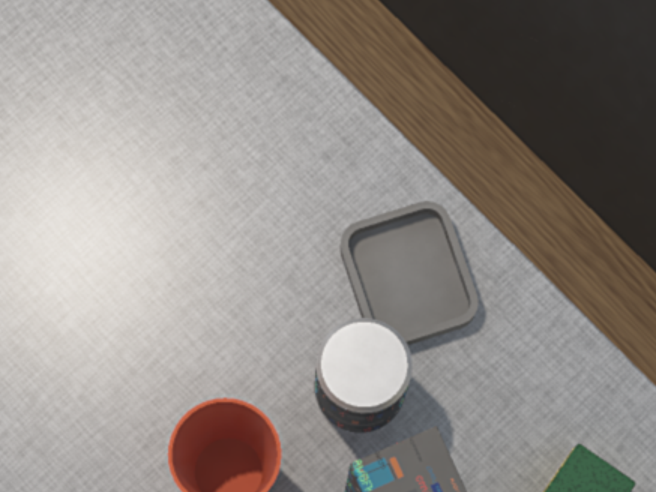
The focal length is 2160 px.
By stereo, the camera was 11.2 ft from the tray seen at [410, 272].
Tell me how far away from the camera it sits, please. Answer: The tray seen at [410, 272] has a depth from the camera of 11.2 ft.
